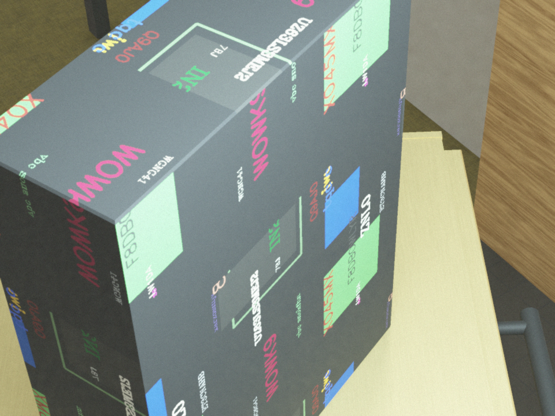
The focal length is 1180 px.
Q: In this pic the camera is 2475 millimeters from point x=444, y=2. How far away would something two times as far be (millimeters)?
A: 4950 millimeters
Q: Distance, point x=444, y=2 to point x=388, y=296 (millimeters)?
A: About 1985 millimeters
